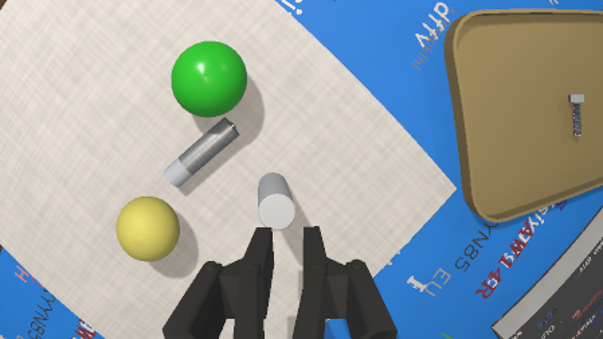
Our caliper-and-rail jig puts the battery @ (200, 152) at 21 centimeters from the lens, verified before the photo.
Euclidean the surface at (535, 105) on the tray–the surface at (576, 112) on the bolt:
4.4 centimeters
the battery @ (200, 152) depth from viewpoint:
21 centimeters
